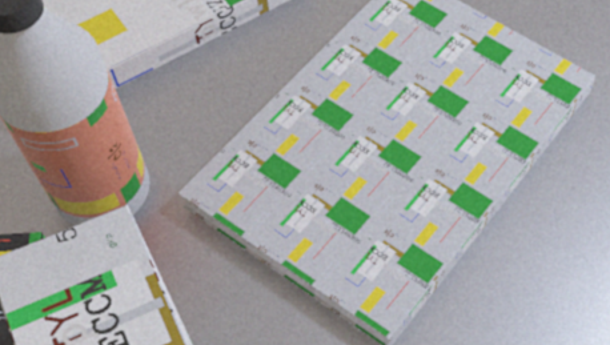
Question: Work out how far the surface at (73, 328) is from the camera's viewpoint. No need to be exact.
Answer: 38 cm

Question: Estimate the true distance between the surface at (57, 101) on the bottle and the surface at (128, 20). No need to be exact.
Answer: 18 cm

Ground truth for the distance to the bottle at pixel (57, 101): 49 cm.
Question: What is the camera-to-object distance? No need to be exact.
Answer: 49 cm

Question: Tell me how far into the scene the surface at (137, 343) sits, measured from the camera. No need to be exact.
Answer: 38 cm

